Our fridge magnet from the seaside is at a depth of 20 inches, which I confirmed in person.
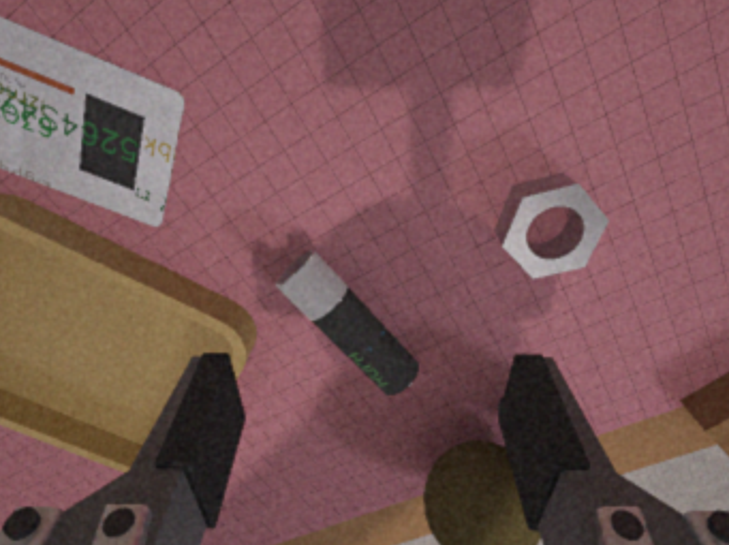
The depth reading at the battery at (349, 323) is 7.1 inches.
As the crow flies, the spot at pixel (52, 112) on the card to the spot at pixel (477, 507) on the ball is 8.9 inches.
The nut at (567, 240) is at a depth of 6.8 inches.
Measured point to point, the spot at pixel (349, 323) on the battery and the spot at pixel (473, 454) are 3.4 inches apart.
